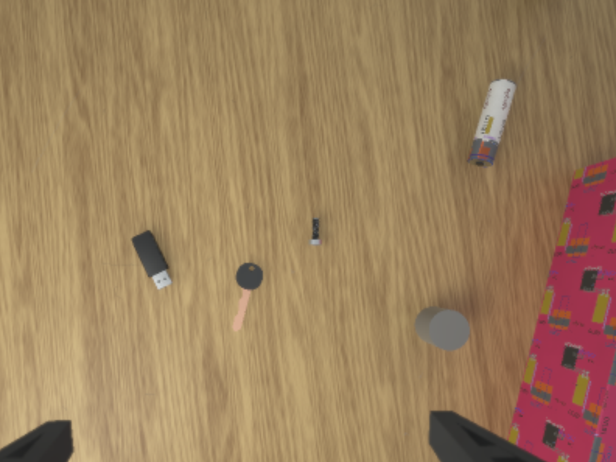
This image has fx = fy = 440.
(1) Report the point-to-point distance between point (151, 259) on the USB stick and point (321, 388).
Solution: 16.9 centimetres
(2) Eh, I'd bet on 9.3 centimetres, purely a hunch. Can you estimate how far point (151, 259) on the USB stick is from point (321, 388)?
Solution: 16.9 centimetres
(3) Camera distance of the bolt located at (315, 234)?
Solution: 35.2 centimetres
